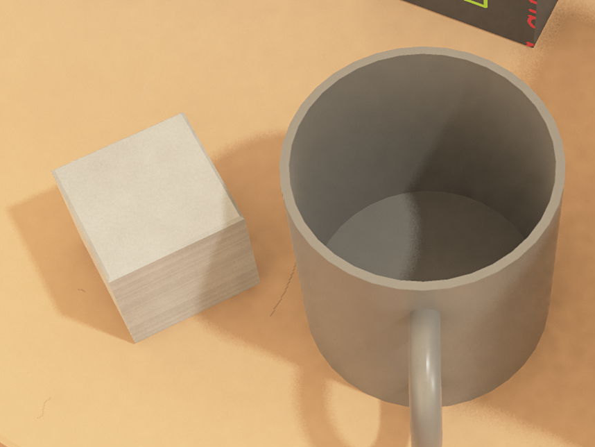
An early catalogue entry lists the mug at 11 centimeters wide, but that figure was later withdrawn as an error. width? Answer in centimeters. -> 8.8
